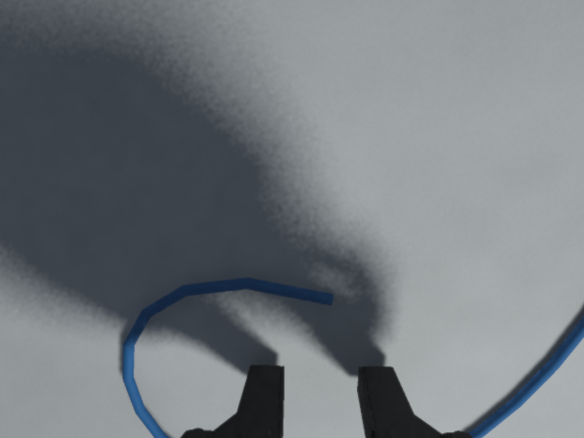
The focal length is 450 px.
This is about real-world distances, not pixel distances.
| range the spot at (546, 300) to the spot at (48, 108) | 6 in |
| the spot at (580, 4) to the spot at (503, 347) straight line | 4 in |
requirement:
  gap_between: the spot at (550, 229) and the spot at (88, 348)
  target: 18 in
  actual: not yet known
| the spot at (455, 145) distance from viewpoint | 5 in |
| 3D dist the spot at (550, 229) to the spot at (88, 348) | 6 in |
